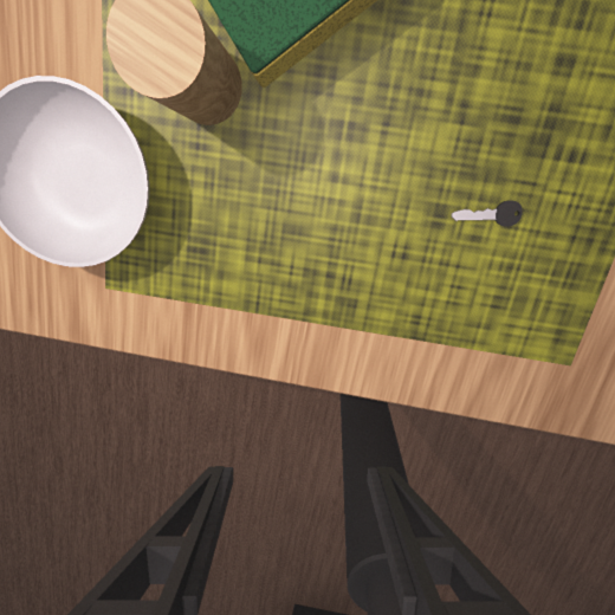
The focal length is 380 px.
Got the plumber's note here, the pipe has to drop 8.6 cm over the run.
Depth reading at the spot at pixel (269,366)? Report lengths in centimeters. 35.1
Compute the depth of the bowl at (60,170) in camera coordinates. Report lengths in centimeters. 30.9
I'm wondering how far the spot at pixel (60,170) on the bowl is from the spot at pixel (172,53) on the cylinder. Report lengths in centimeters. 16.5
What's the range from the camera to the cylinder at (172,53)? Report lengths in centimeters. 20.7
